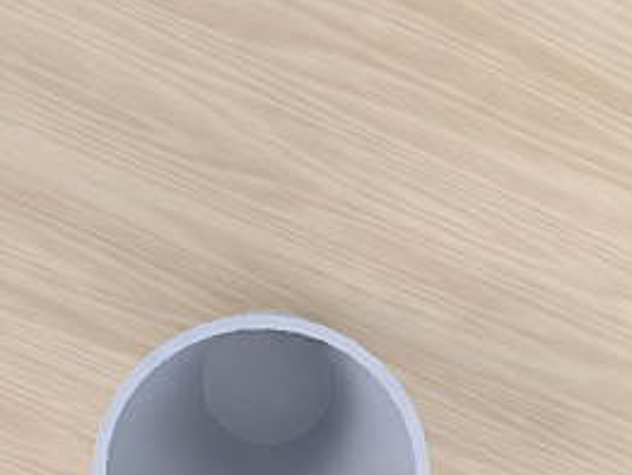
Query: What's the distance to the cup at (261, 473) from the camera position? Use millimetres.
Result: about 218 millimeters
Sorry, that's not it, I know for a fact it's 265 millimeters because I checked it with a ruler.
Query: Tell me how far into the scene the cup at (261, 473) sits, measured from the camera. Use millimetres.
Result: 265 millimeters
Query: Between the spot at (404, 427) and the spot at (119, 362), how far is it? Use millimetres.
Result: about 155 millimeters
